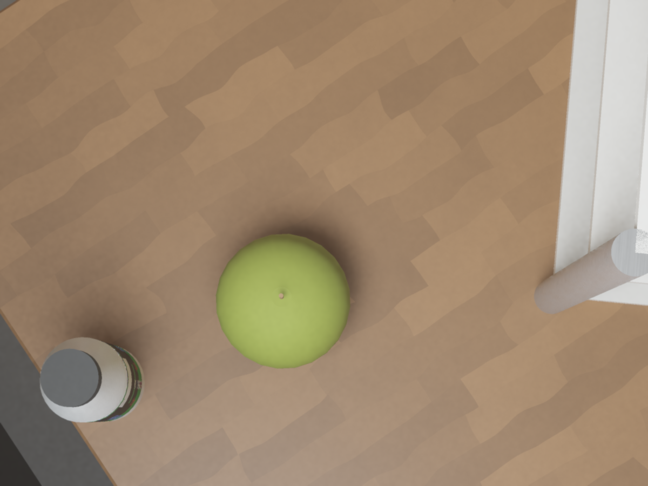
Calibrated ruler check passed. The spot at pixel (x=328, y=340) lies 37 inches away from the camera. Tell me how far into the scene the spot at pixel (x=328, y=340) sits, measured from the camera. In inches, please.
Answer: 37 inches
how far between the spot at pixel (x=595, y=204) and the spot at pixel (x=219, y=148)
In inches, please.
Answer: 10 inches
